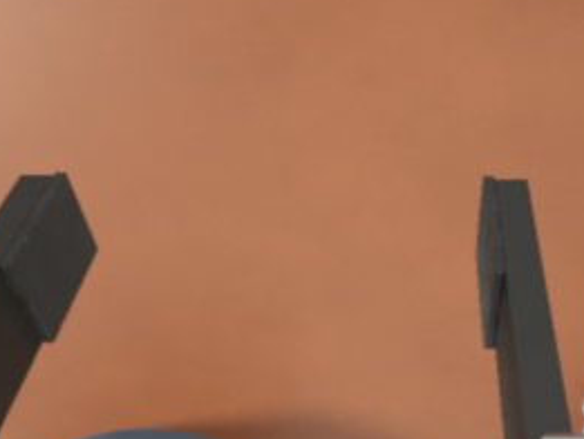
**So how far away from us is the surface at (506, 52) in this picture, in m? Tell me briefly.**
It's about 0.177 metres away.

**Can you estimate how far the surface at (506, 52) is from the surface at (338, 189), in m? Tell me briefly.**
Straight line: 0.064 metres.

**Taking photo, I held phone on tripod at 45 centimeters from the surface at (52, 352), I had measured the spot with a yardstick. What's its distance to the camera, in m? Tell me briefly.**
According to the information above, 0.45 metres.

